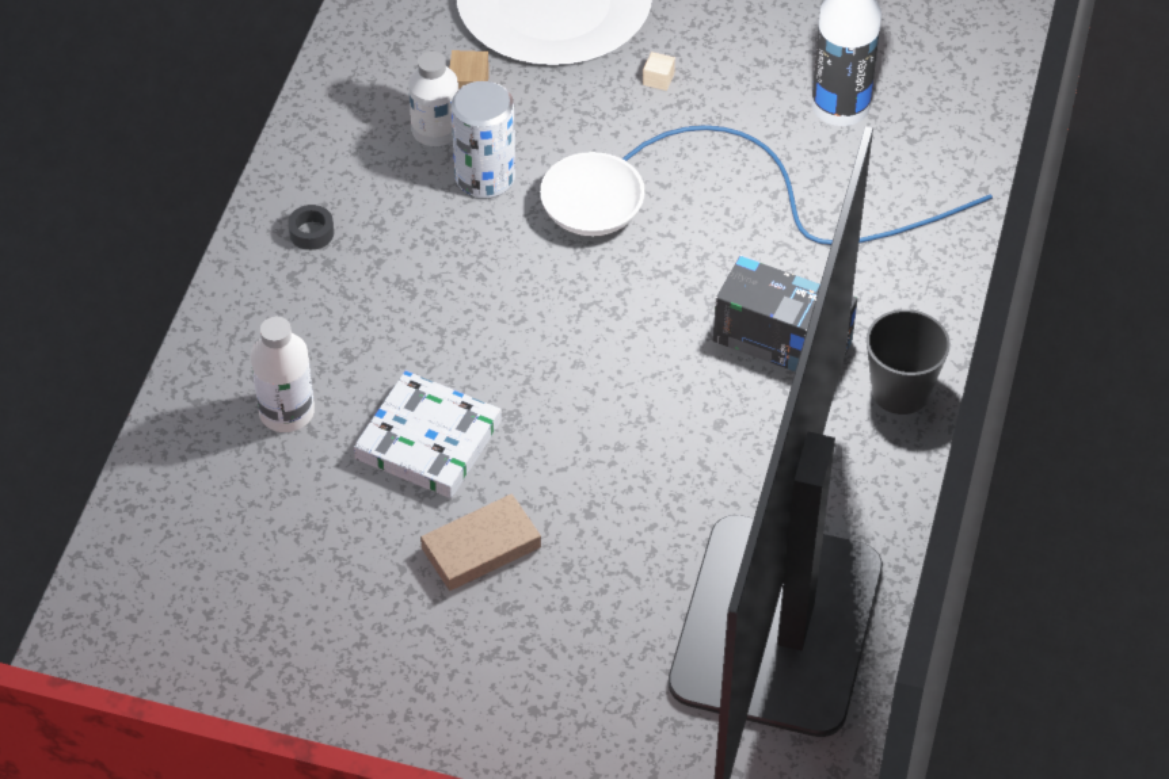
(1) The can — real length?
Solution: 0.4 feet.
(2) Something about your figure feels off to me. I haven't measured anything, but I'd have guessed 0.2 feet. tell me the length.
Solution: 0.4 feet.
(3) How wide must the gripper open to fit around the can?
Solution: 0.2 feet.
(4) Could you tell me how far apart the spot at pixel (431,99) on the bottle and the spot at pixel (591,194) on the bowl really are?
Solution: 0.7 feet.
